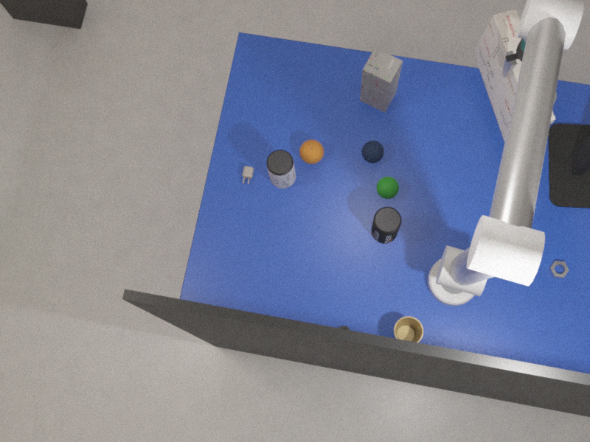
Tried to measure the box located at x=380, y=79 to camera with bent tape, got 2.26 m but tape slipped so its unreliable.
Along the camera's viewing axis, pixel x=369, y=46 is 2.87 m out.
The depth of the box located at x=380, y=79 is 1.81 m.
